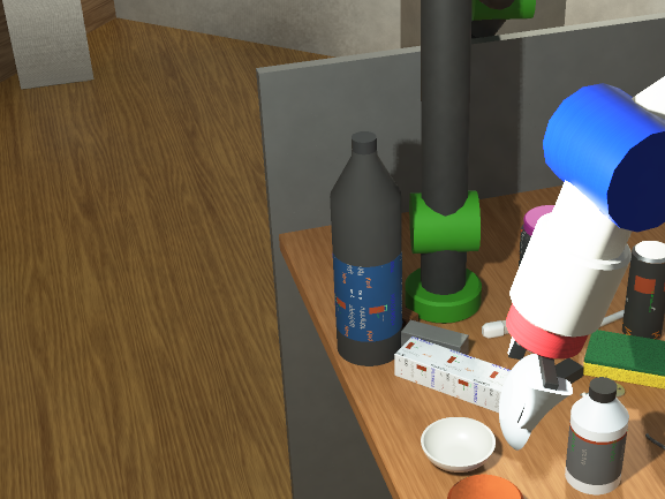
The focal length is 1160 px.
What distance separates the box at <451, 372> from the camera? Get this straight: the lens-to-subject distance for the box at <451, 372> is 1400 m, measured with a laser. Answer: 1400 m can't be right. It looks like about 1444 millimeters.
